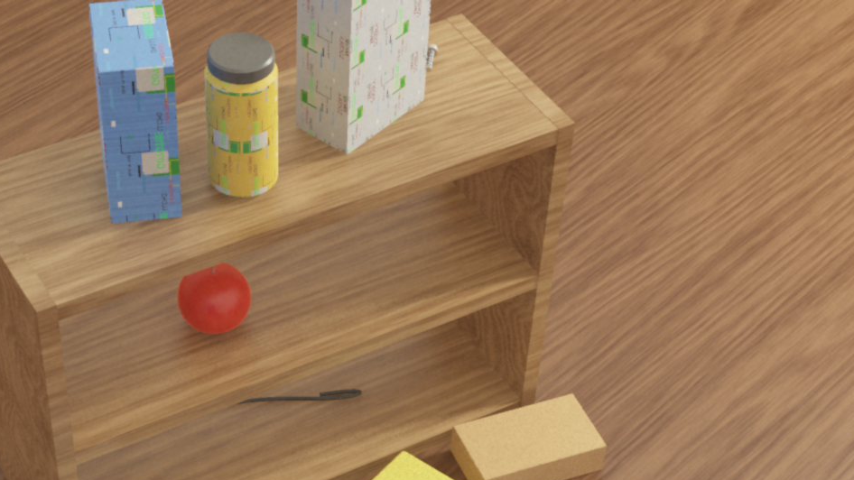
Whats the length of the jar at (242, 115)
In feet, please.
Probably 0.5 feet.

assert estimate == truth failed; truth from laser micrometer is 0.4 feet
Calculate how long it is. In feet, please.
From what you told me, 0.4 feet.

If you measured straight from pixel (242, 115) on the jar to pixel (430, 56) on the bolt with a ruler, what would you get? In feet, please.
I get 0.8 feet.

